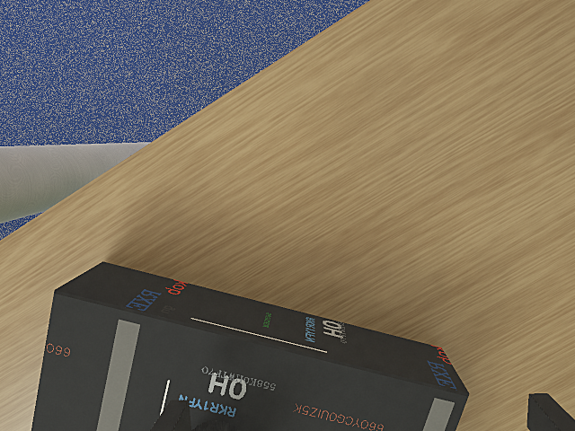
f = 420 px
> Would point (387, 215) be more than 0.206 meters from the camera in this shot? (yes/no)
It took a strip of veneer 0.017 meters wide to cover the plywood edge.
No
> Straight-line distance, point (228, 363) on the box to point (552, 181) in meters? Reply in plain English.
The segment joining point (228, 363) on the box and point (552, 181) has a length of 0.144 meters.
